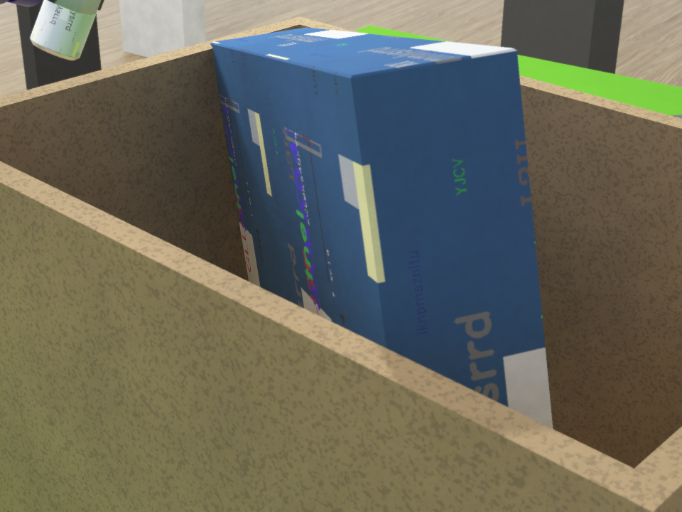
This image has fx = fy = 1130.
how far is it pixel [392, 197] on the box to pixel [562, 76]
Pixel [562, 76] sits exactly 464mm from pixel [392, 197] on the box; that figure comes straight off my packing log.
As the crow flies, pixel [392, 197] on the box to pixel [562, 76] is 464mm.
